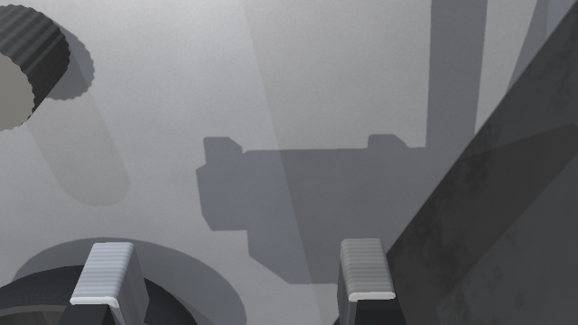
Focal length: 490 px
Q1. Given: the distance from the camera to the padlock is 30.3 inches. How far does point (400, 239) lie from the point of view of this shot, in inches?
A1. 30.9

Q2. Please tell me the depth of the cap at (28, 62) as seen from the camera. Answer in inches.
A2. 4.9

